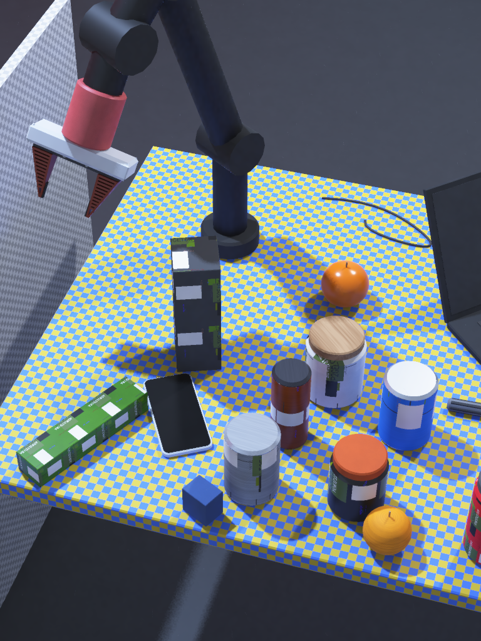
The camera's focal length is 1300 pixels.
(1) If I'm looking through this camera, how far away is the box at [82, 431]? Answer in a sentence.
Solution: The box at [82, 431] is at a depth of 1.78 metres.
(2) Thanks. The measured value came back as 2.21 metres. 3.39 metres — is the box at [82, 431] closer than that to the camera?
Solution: Yes
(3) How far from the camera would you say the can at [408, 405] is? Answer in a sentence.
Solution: The z-distance from the camera to the can at [408, 405] is 2.16 metres.
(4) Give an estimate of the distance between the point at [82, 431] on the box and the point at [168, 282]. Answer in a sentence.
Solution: The Euclidean distance from the point at [82, 431] on the box to the point at [168, 282] measures 0.45 metres.
